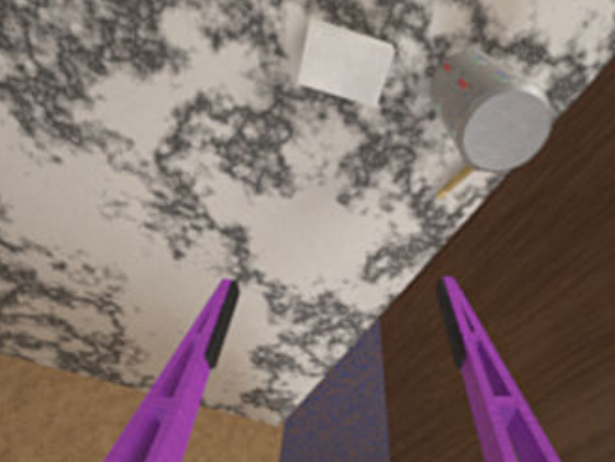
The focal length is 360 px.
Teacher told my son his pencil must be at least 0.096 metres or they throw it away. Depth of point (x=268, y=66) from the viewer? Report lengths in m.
0.351
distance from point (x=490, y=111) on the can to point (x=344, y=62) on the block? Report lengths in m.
0.135
